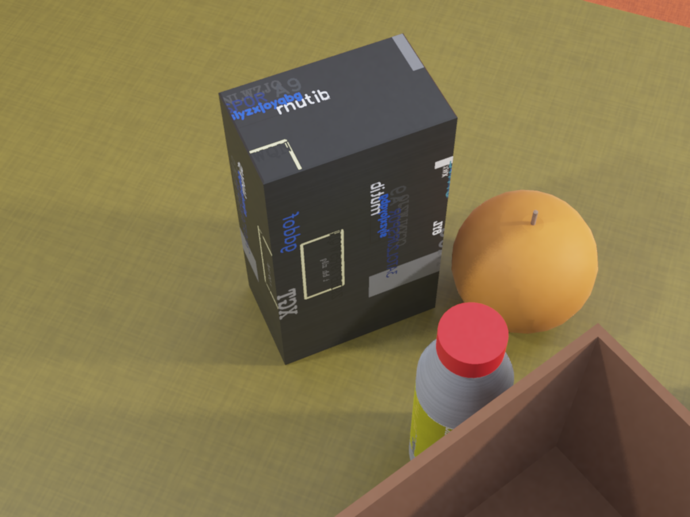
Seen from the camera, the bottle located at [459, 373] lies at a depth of 18 inches.
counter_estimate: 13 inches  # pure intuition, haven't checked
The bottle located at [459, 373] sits 18 inches from the camera.
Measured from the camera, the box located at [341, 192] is 19 inches away.
